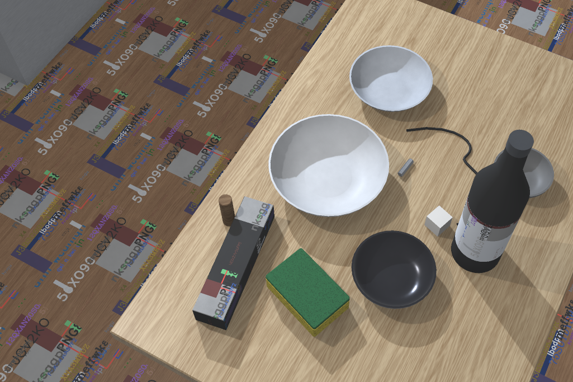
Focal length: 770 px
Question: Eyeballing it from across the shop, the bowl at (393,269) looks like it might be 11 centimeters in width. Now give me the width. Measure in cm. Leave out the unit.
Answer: 12.5

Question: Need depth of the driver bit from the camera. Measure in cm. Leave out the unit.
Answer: 124.8

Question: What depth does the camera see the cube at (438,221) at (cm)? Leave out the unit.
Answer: 117.4

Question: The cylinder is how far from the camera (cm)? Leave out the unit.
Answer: 115.3

